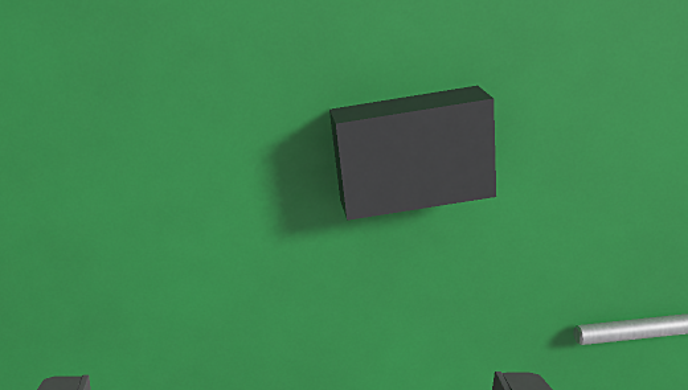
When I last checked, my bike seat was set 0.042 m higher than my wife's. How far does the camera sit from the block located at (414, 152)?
Somewhere near 0.215 m.
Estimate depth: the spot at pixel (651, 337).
Estimated at 0.269 m.
